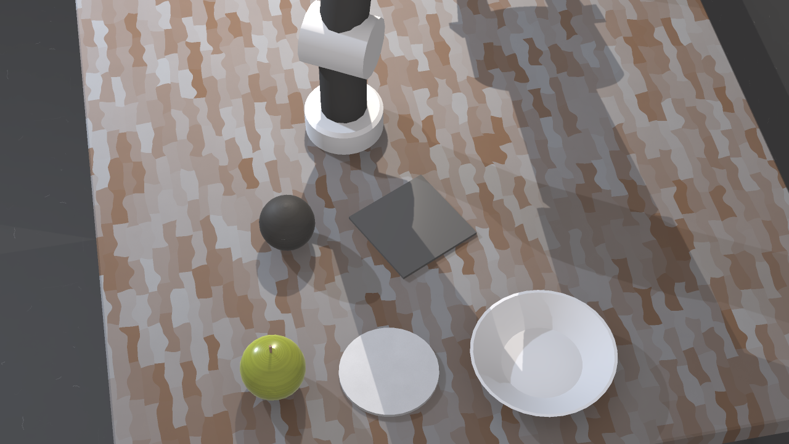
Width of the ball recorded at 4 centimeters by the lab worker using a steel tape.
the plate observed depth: 98 centimeters.
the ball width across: 4 centimeters.
